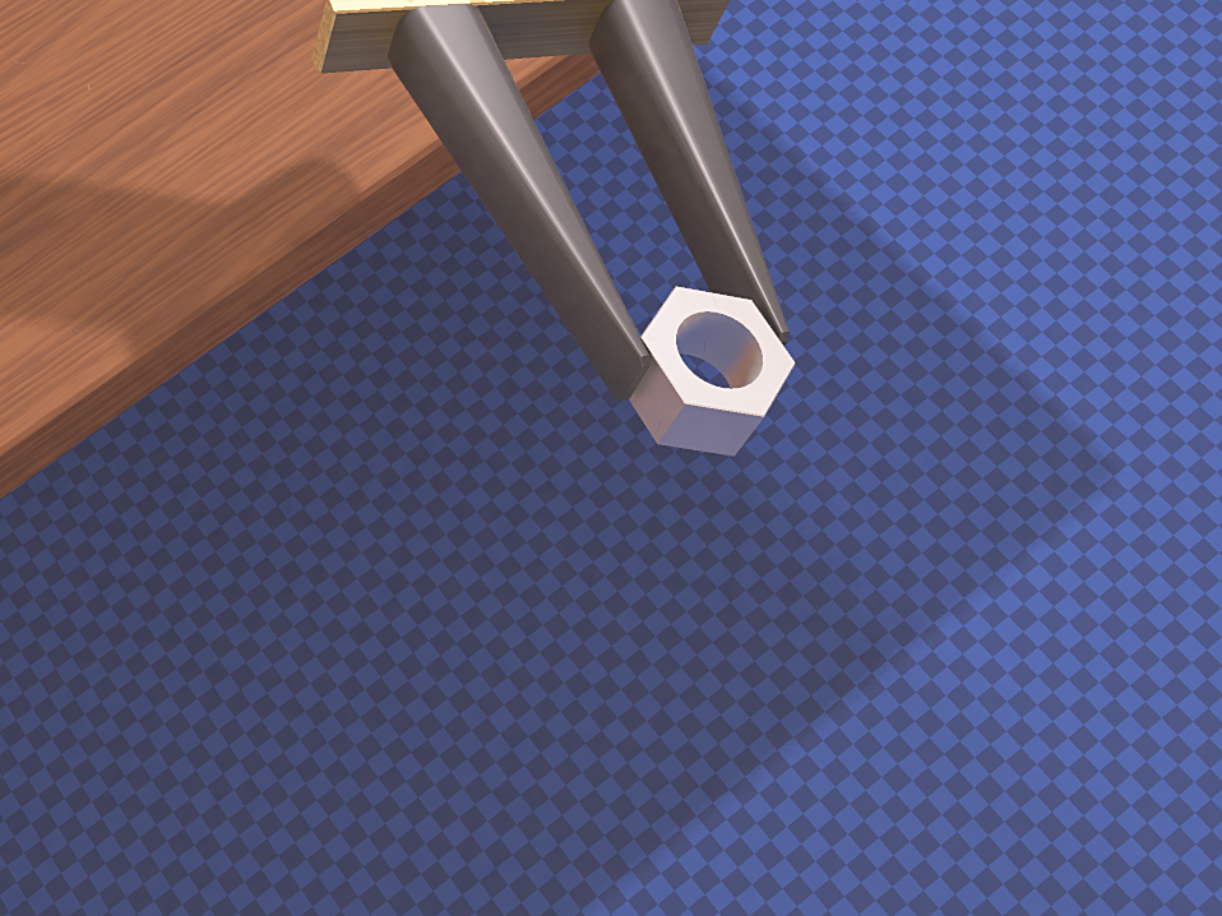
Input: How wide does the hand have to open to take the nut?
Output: 1.2 in
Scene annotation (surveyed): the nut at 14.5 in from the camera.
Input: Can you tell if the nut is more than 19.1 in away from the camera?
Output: nope
